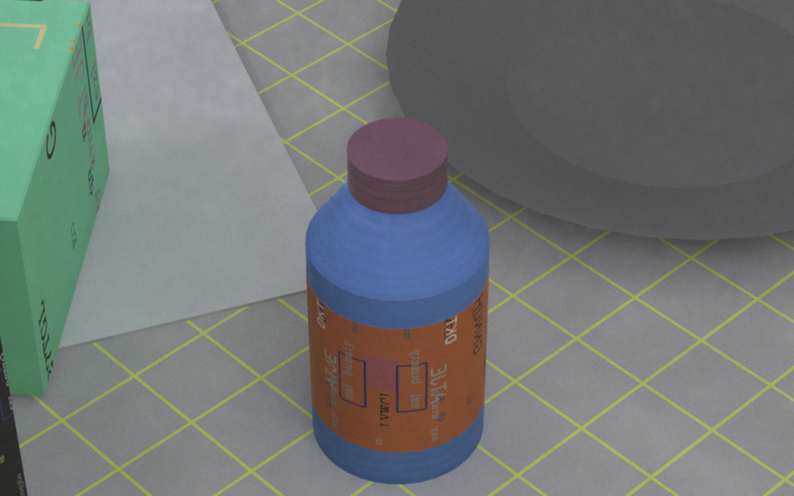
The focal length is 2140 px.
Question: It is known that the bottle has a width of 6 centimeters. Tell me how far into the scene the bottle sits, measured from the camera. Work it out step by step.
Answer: Physical span = 6.0 cm (from the question)
Edges: (307, 301), (487, 301)
Apparent span = 487 − 307 = 180 px
Distance = focal length × physical span ÷ apparent span = 2140 × 6.0 ÷ 180 = 71.3 cm
